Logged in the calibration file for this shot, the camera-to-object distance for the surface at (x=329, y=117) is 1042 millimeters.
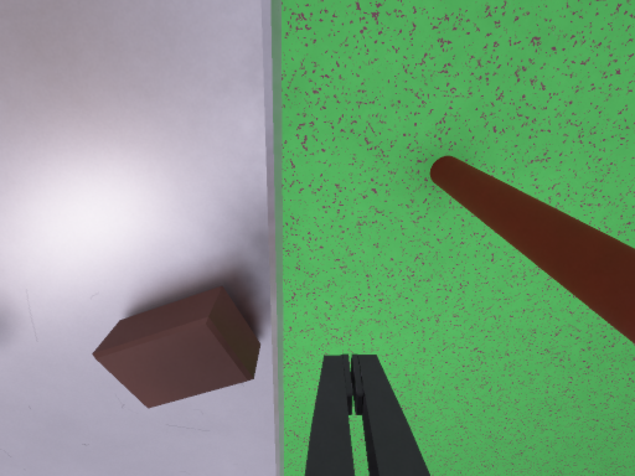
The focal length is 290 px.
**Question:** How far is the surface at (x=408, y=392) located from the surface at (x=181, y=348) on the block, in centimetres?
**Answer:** ~194.1 cm

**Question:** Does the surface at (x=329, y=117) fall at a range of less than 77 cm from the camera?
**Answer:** no

